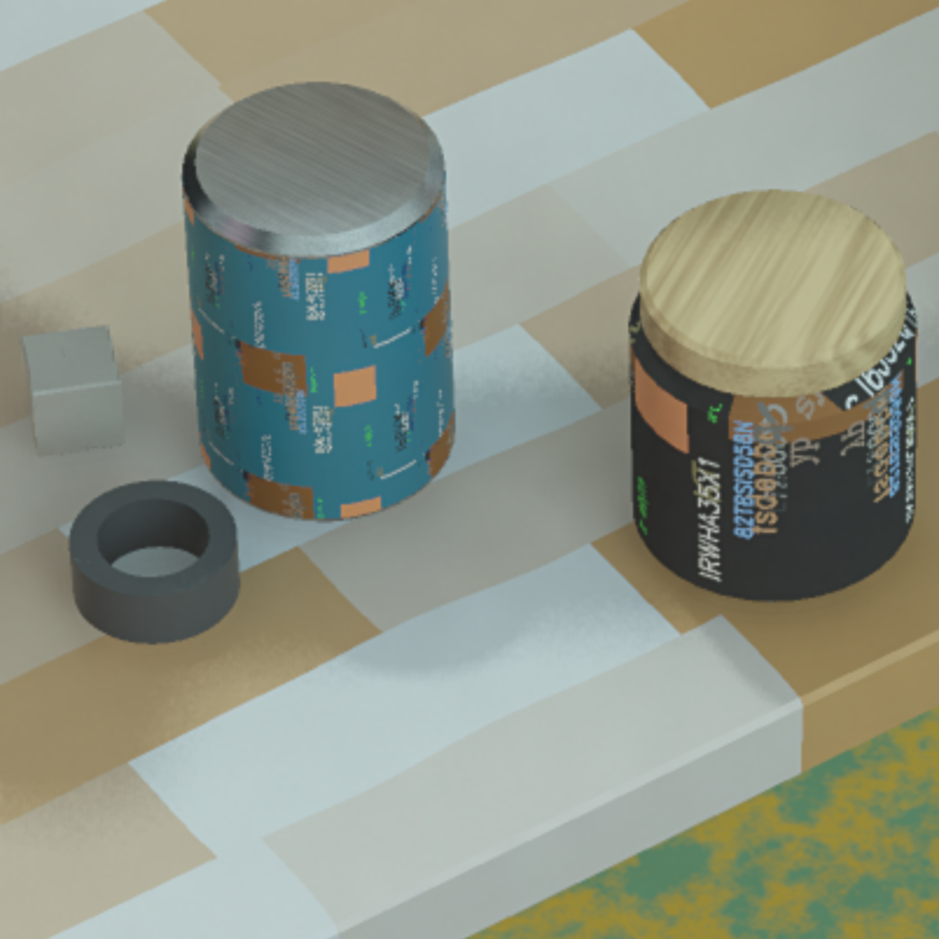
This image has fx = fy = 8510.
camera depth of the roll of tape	2.4 metres
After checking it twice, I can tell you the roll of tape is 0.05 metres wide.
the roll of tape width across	0.05 metres
